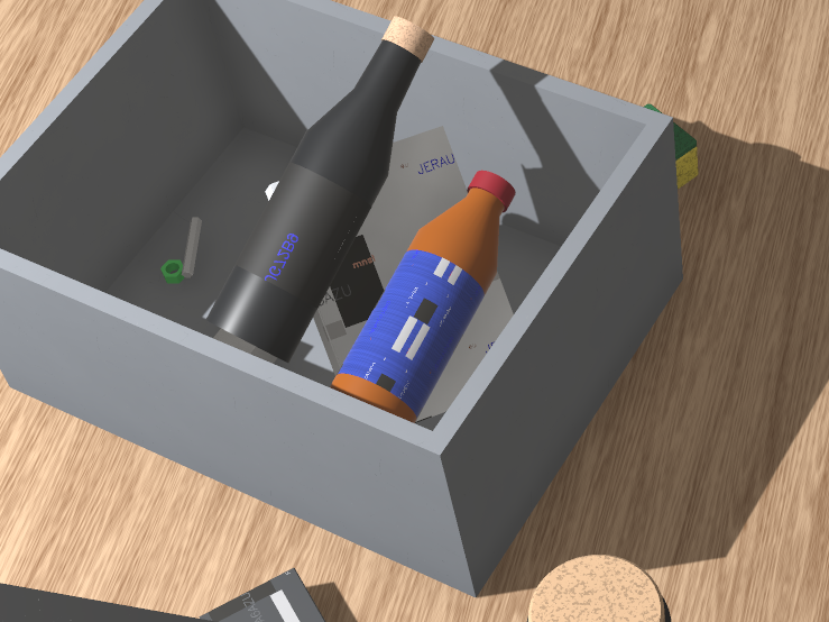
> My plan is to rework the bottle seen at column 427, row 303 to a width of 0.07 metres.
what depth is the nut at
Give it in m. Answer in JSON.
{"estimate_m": 1.48}
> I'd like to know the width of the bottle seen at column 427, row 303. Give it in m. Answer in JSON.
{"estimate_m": 0.06}
